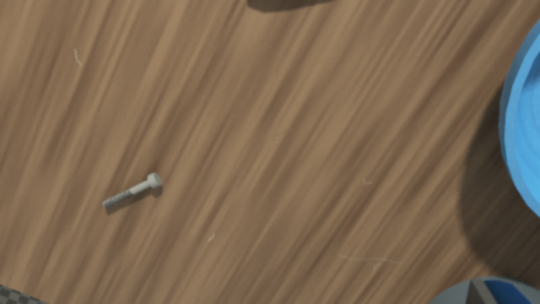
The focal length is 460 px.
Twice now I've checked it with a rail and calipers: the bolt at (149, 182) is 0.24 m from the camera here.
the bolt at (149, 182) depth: 0.24 m
